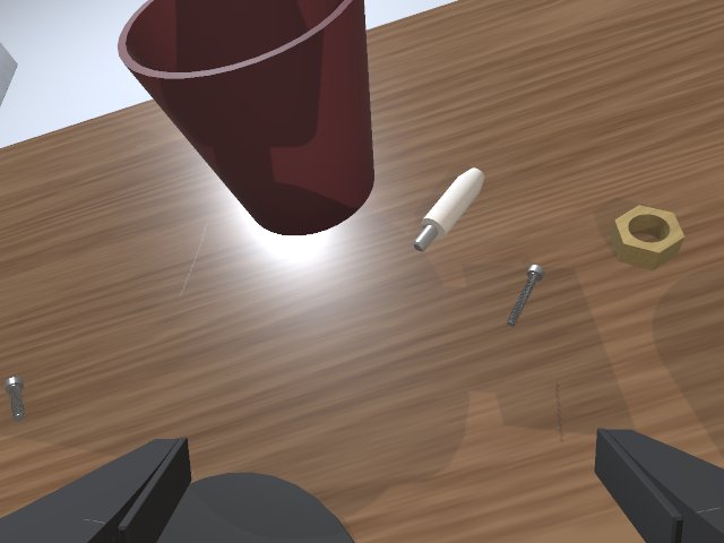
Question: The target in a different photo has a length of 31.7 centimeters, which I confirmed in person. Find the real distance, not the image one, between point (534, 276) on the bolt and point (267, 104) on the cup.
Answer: 10.8 centimeters

